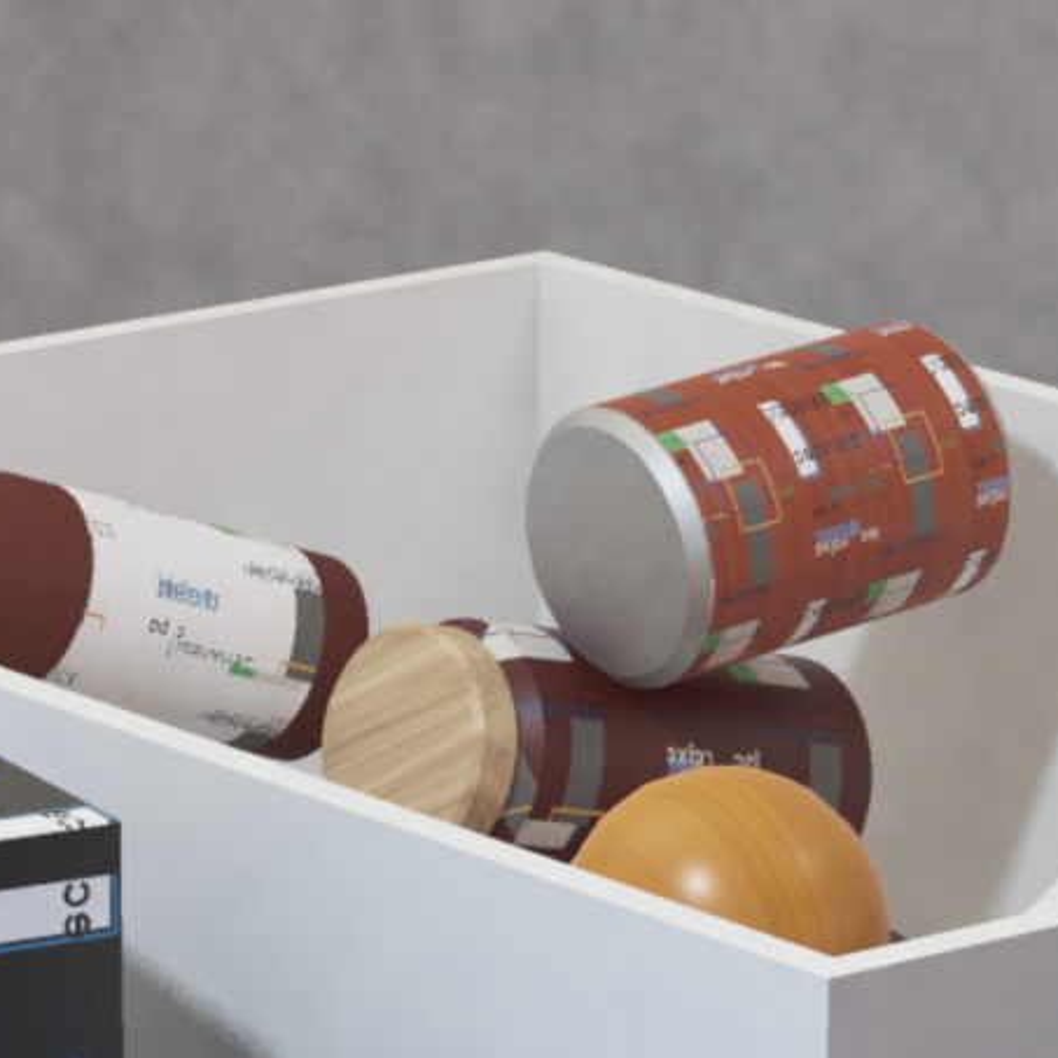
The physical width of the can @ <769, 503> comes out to 7 cm.
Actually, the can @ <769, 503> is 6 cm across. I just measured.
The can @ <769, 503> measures 6 cm across.
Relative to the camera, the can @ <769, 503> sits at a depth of 197 cm.
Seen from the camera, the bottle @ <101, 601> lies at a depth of 198 cm.
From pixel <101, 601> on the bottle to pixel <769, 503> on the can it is 14 cm.
